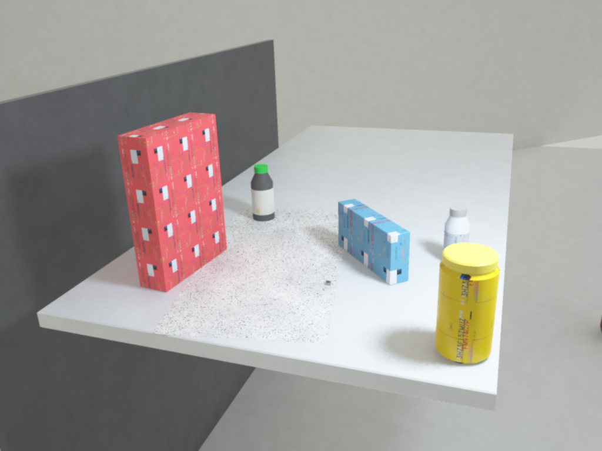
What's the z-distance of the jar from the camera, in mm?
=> 746 millimetres
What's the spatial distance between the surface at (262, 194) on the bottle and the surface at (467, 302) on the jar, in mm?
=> 625 millimetres
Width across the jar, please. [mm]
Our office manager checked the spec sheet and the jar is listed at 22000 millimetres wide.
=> Roughly 73 millimetres. The 22000 millimetres figure must have the wrong number or unit.
